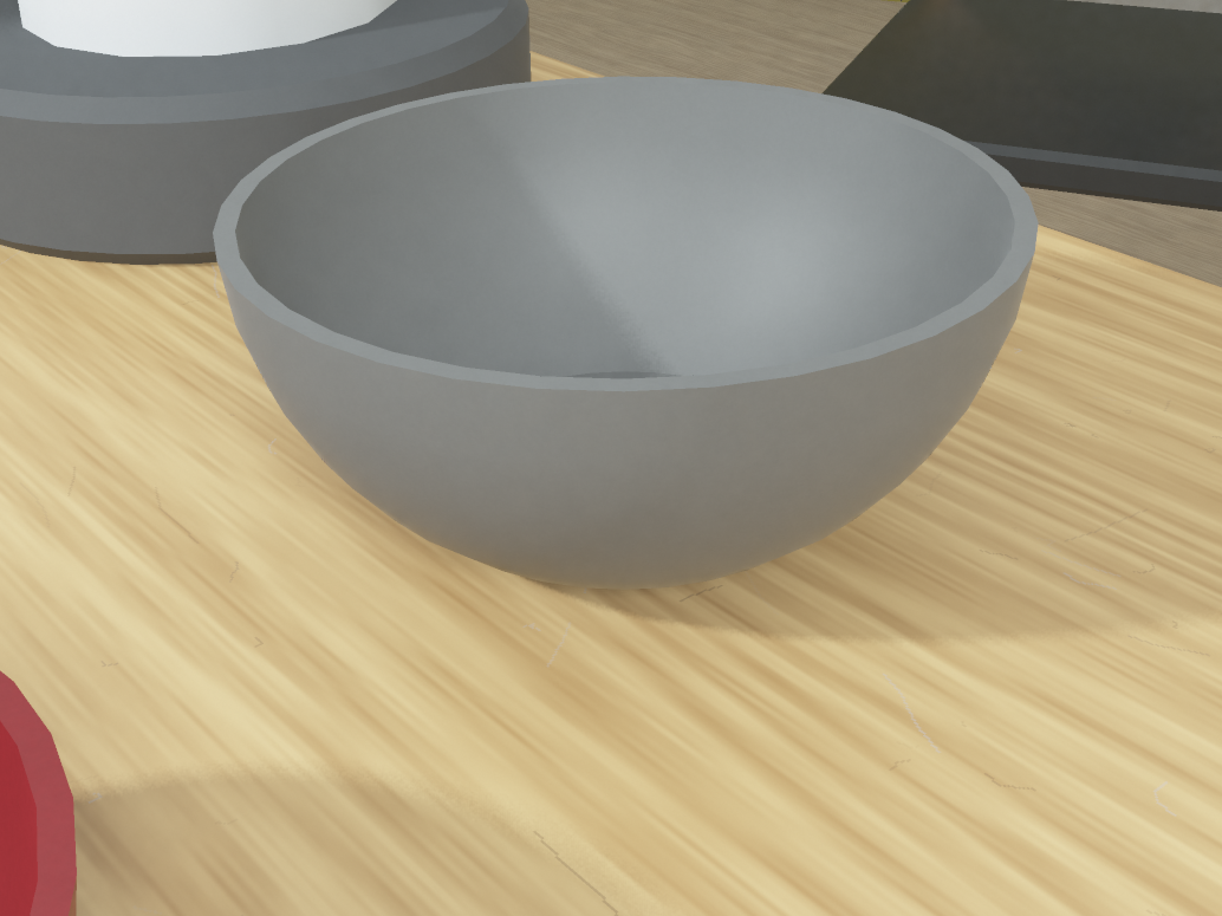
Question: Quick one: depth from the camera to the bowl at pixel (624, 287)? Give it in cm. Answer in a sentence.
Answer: That's 28.9 cm.

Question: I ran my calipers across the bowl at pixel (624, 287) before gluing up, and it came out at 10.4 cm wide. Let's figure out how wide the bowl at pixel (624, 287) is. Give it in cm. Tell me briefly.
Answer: 10.4 cm wide.

